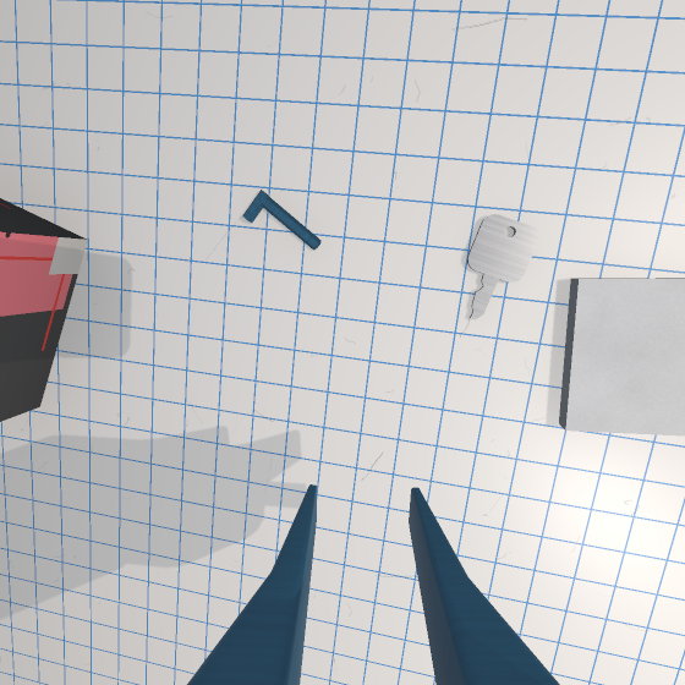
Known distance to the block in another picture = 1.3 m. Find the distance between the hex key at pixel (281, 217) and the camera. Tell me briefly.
Somewhere near 0.172 m.
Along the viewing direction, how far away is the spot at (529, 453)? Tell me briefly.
Depth: 0.177 m.
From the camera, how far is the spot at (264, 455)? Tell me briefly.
Looks like 0.197 m.
